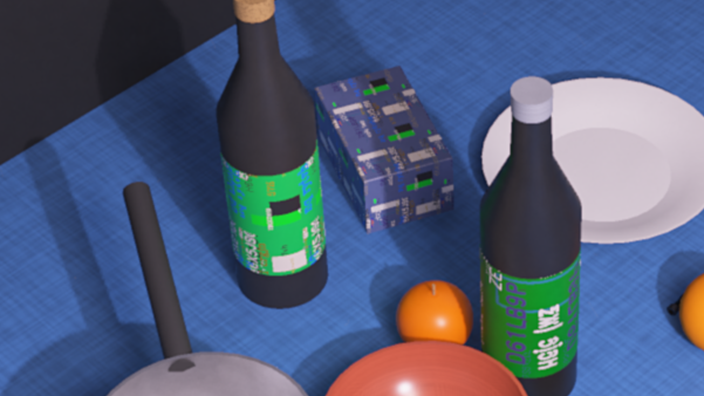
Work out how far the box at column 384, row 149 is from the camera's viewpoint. 6.1ft
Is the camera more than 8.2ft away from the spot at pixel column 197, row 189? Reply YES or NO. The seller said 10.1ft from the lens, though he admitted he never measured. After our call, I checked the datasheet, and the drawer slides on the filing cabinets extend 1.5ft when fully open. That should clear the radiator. NO
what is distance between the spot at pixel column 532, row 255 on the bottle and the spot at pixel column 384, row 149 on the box 0.9ft
